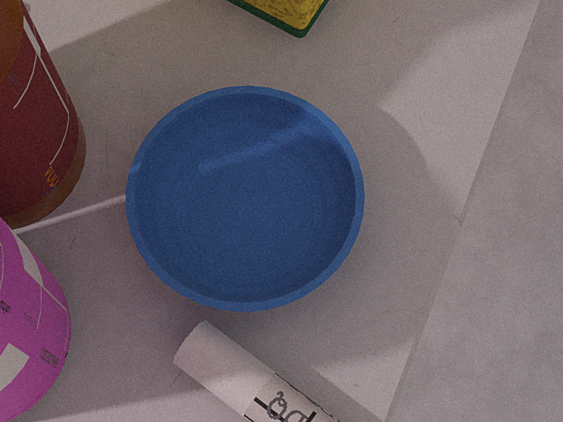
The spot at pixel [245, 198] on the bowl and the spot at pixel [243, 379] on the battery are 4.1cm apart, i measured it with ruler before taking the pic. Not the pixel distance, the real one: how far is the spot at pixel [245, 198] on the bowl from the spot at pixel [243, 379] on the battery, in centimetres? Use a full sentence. The segment joining the spot at pixel [245, 198] on the bowl and the spot at pixel [243, 379] on the battery has a length of 4.1cm.
